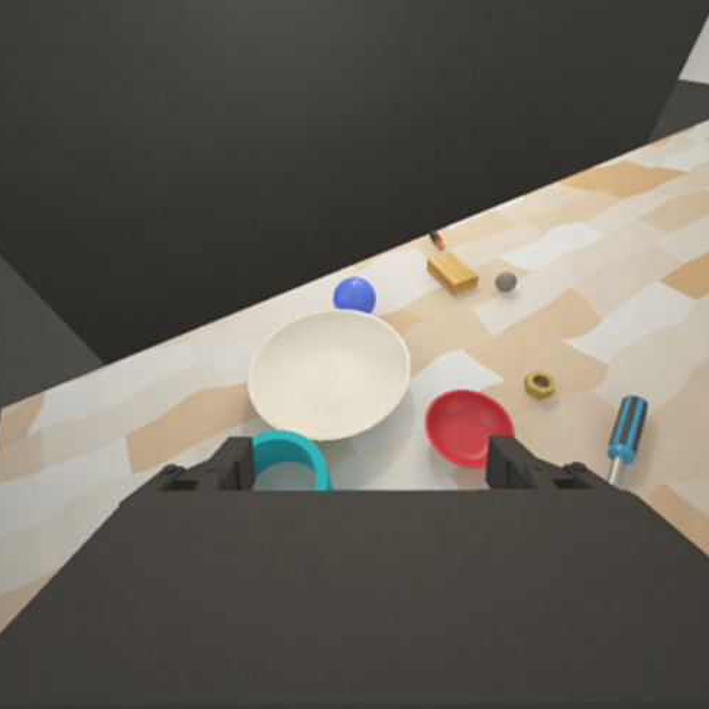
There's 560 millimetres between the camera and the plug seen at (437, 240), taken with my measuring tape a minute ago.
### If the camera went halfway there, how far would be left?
280 millimetres

